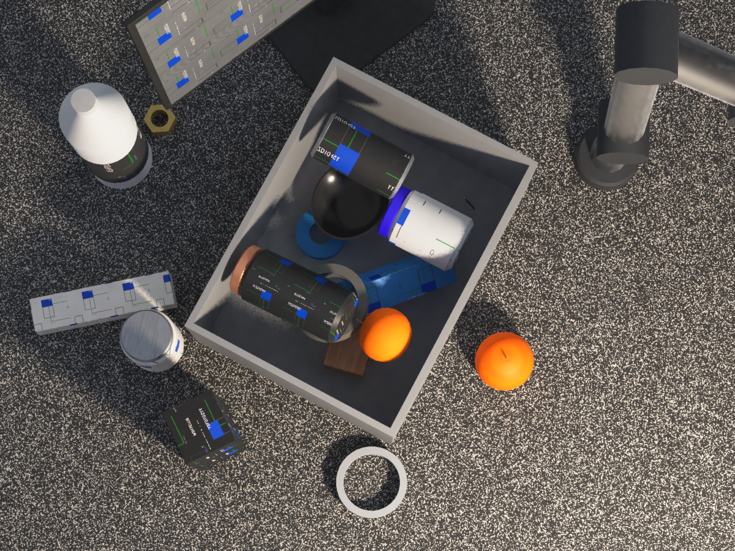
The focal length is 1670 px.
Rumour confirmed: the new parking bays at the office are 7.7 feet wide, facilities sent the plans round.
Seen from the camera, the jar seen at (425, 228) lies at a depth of 7.1 feet.
